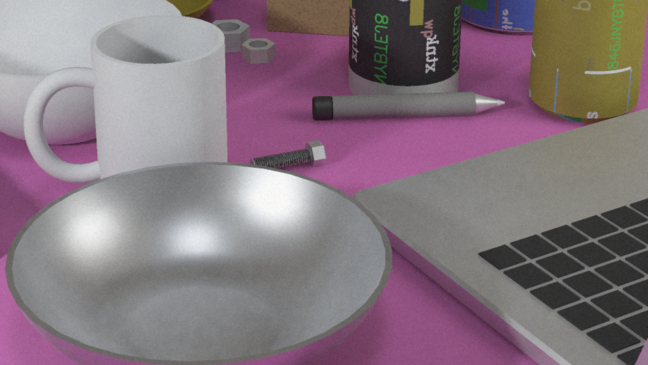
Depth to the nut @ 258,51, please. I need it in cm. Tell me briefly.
Approximately 90 centimetres.
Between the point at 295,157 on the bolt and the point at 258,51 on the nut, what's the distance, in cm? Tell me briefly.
Straight line: 15 centimetres.
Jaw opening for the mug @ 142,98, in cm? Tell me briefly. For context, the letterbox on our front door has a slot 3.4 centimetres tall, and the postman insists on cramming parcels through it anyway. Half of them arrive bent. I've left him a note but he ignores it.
Just about 10 centimetres.
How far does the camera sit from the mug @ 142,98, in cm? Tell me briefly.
Close to 68 centimetres.
